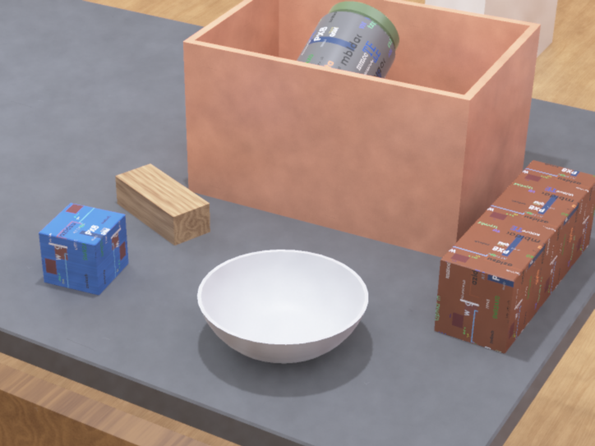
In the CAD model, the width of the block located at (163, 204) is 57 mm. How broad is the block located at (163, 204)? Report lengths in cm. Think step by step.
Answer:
Physical size = 5.7 cm (your figure)
No estimate is needed, so the answer is 5.7 cm.
